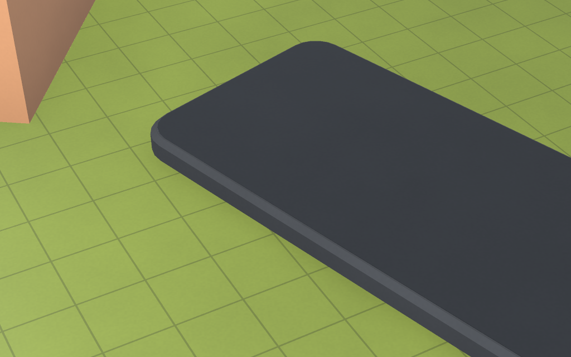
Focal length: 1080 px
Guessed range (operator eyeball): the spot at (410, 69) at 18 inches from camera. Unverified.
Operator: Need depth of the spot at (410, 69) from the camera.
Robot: About 13.2 inches.
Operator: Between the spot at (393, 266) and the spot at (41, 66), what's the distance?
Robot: Looks like 5.2 inches.
